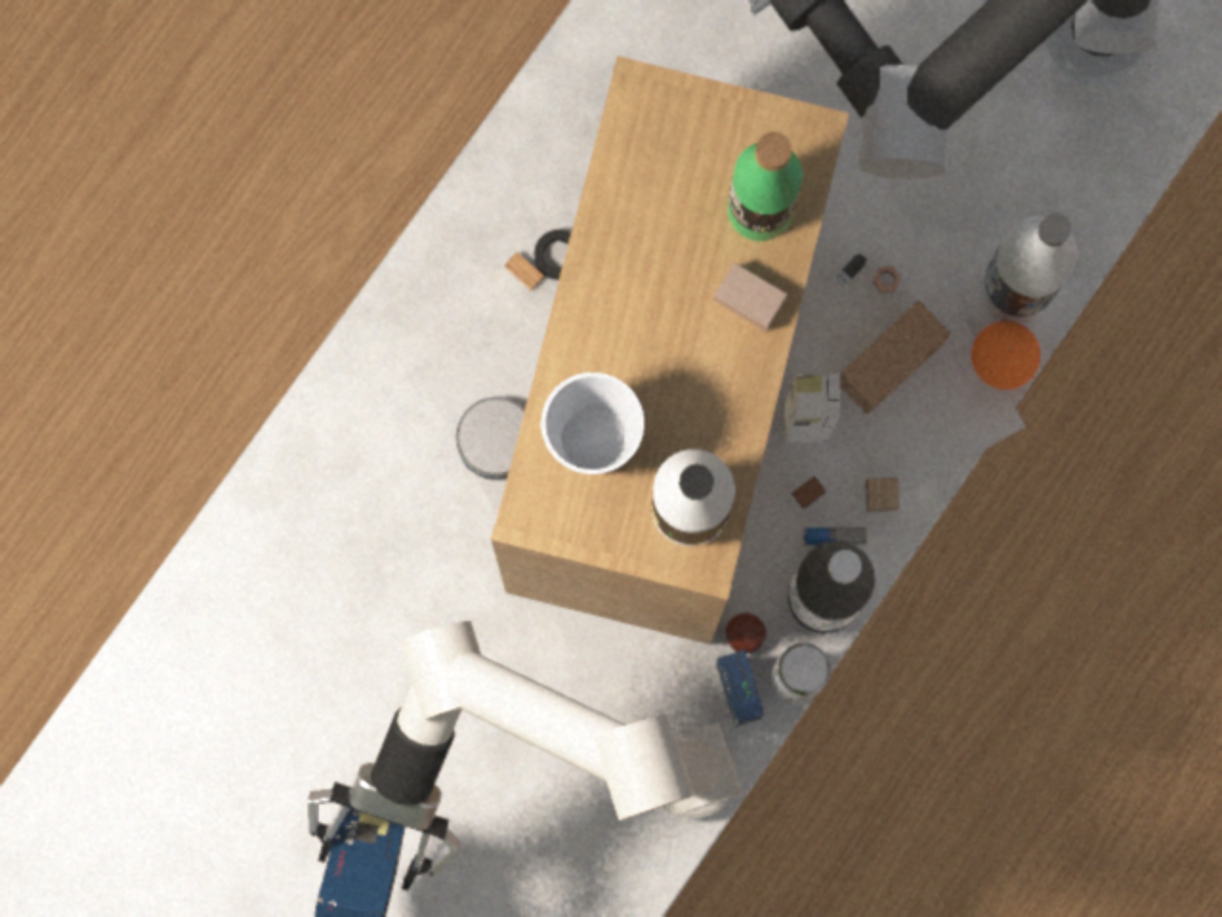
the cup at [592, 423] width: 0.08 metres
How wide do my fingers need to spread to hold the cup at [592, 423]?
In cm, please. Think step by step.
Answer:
Physical size = 8.0 cm (as stated)
No estimate is needed, so the answer is 8.0 cm.
